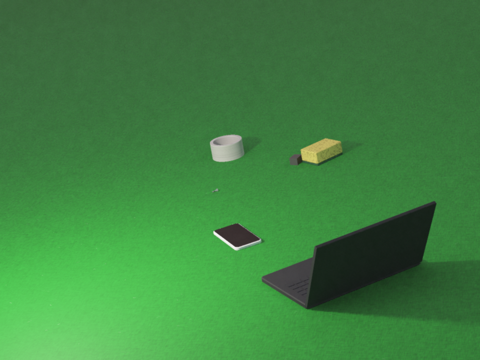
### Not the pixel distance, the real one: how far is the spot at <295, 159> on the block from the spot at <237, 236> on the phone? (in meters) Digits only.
0.5

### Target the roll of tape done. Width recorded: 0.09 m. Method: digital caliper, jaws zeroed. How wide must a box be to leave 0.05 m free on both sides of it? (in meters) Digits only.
0.19

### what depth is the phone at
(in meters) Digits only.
3.17

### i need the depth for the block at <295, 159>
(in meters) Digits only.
3.59

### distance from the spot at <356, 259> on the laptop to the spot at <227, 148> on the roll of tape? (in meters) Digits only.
1.06

